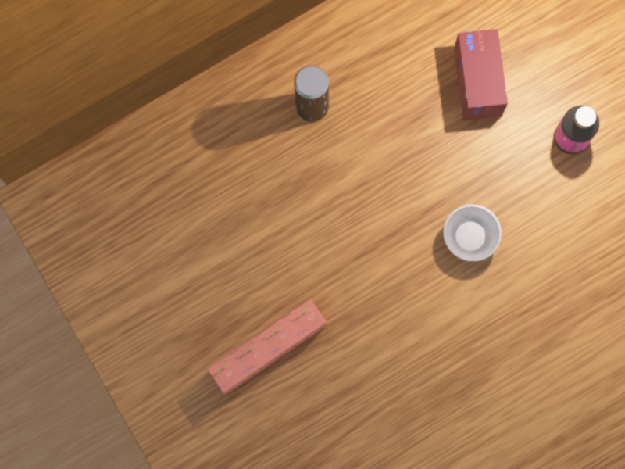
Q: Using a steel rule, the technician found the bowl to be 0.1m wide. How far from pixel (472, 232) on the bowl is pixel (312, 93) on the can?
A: Measured point to point, pixel (312, 93) on the can and pixel (472, 232) on the bowl are 0.4m apart.
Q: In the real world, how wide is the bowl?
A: The width across the bowl works out to 0.1m.
